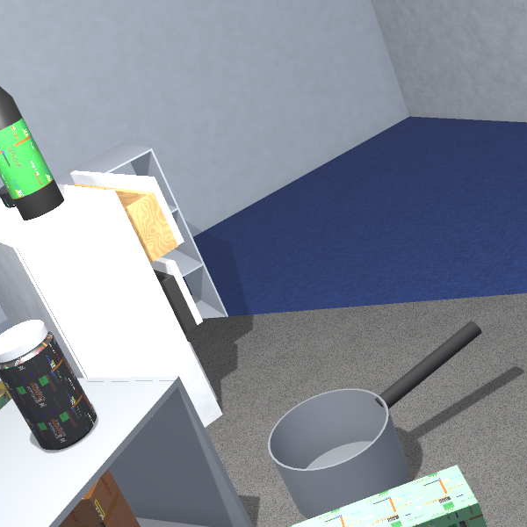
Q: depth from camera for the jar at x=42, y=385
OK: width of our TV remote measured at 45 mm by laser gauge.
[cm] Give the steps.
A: True span ≈ 7.5 cm
Opposite edges: (15, 401), (71, 369)
Span in the image = √((71 - 15)² + (401 - 369)²) = 64 px
Focal length ≈ 820 px
Depth = focal length × true span / span in the image = 820 × 7.5 / 64 = 96.1 cm
